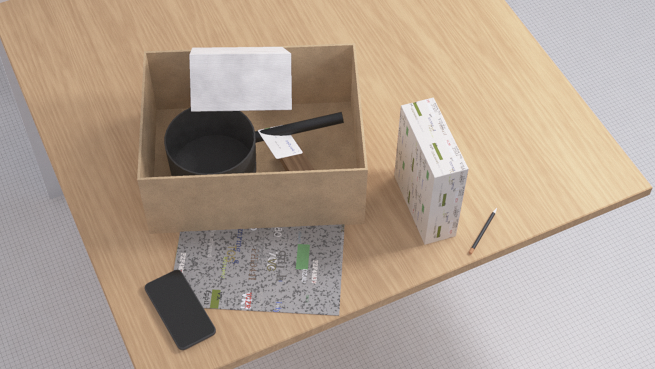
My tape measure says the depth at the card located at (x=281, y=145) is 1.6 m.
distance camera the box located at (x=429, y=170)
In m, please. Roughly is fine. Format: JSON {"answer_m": 1.5}
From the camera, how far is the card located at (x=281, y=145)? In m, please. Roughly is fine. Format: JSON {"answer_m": 1.6}
